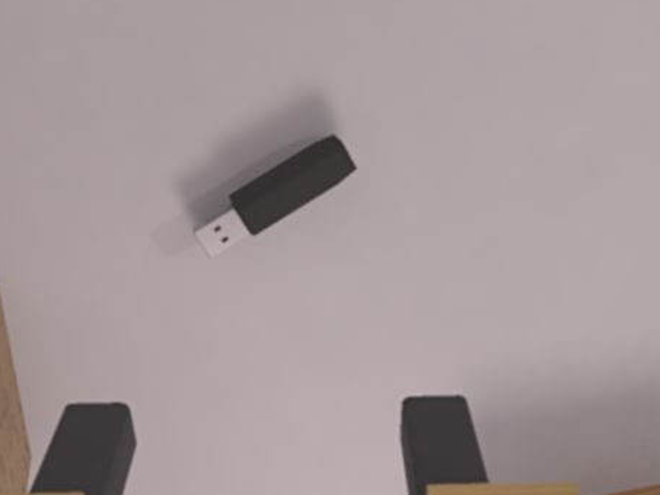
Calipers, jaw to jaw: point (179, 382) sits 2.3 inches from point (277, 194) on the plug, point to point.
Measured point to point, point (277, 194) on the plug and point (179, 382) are 2.3 inches apart.
